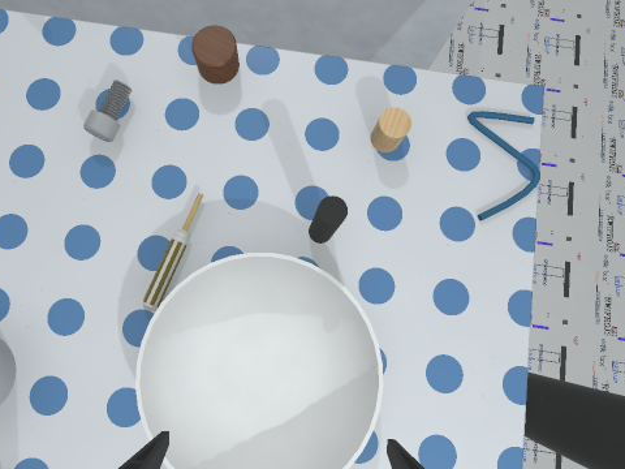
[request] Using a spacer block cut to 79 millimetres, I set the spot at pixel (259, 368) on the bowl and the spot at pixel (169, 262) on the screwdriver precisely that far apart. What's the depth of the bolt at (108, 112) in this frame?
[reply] That's 265 millimetres.
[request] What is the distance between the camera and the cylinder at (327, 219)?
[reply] The depth is 217 millimetres.
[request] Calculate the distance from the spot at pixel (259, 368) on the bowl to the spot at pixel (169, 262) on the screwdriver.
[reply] I get 79 millimetres.
